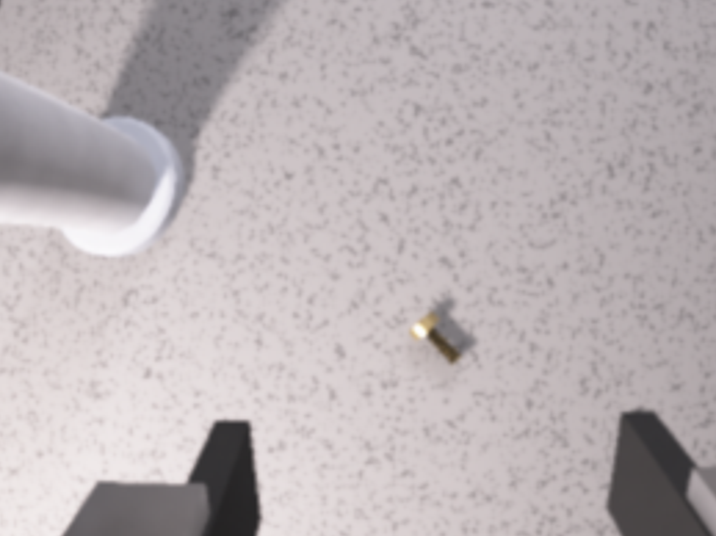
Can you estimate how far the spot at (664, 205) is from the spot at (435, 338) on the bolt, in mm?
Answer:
171mm.
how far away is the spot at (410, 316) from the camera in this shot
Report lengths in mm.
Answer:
412mm.
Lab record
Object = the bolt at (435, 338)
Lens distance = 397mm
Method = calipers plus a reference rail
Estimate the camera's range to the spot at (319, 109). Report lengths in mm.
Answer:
425mm.
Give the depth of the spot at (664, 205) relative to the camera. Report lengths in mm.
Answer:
401mm.
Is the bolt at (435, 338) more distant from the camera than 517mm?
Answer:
No.
